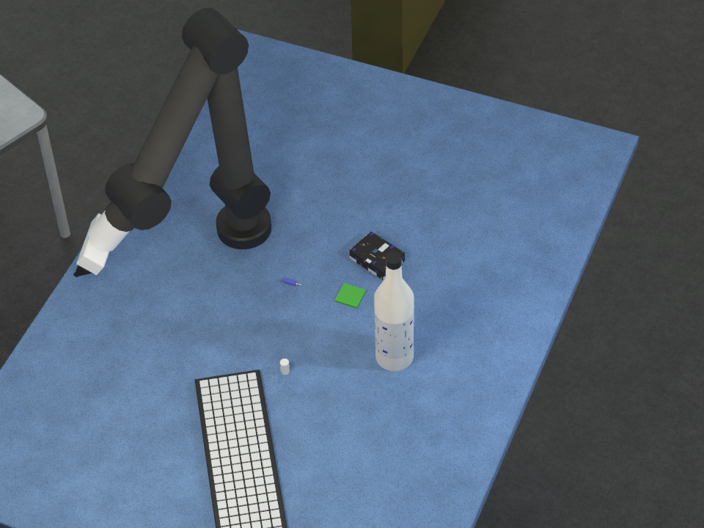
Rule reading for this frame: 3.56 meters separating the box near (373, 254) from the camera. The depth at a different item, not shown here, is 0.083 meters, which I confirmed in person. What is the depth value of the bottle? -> That's 3.28 meters.
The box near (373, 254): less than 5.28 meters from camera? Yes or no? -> Yes
